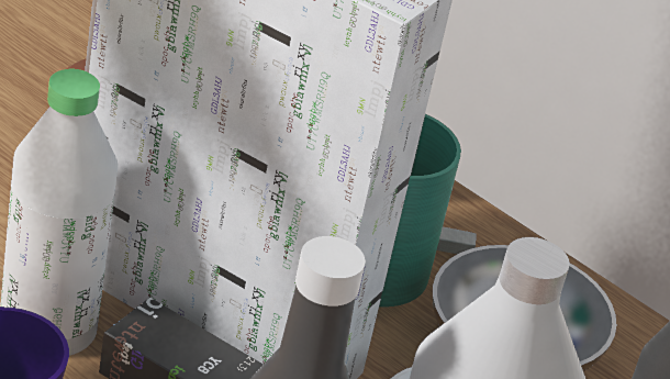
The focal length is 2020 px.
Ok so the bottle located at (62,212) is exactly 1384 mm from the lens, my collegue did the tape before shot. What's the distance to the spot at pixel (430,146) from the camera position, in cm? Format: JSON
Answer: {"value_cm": 157.4}
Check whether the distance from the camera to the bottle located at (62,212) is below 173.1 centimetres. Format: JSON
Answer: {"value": true}
